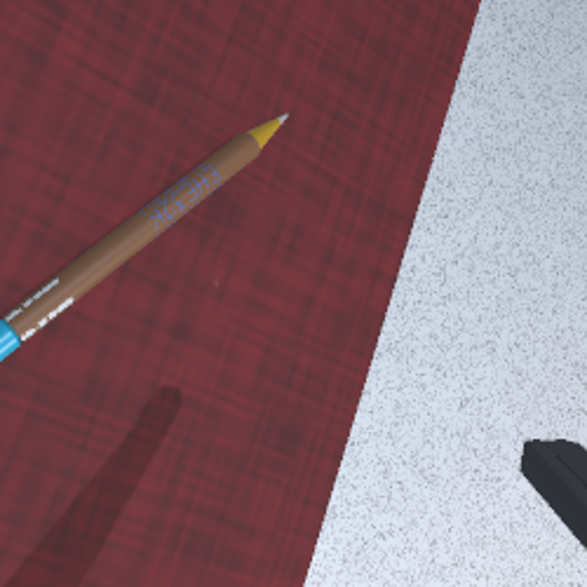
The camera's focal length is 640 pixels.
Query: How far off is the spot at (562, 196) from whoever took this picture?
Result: 1286 millimeters
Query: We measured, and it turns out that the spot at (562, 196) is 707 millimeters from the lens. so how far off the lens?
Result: 707 millimeters
